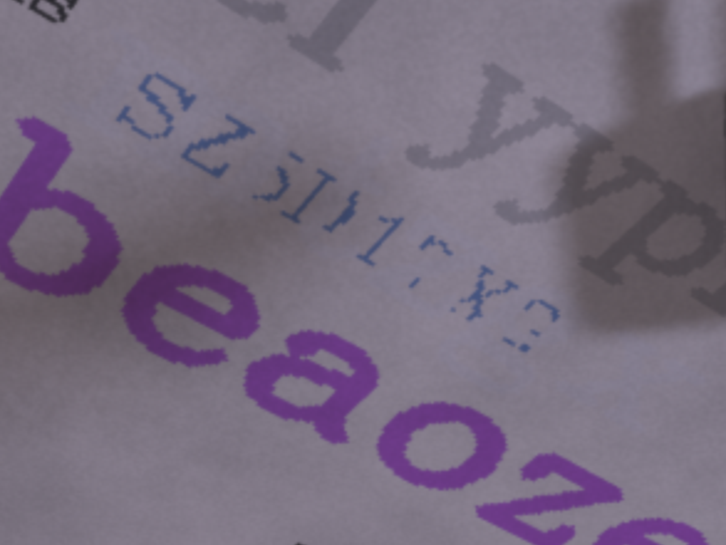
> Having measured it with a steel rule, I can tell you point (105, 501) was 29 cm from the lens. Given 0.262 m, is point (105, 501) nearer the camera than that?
Nope.
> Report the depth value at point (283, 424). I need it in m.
0.271 m.
